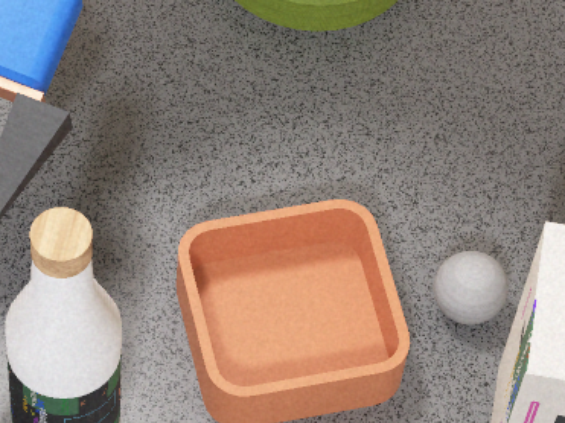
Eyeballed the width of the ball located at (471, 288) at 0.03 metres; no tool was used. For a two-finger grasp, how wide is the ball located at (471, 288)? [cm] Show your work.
Depth ≈ 137.0 cm
Edge pixels: (434, 288), (507, 288)
Size in the image = 507 - 434 = 73 px
Focal length ≈ 2400 px
Actual size = depth · size in the image / focal length = 137.0 · 73 / 2400 = 4.2 cm
